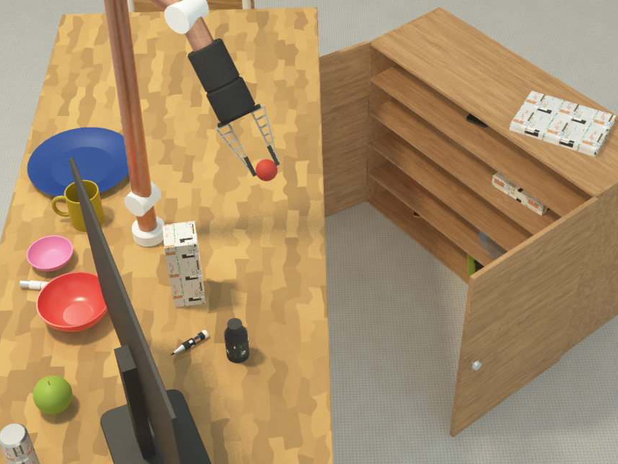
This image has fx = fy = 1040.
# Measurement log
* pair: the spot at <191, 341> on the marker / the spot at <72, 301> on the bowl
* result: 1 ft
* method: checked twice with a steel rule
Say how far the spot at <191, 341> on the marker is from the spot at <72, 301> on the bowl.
1 ft.
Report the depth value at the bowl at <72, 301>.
7.6 ft.
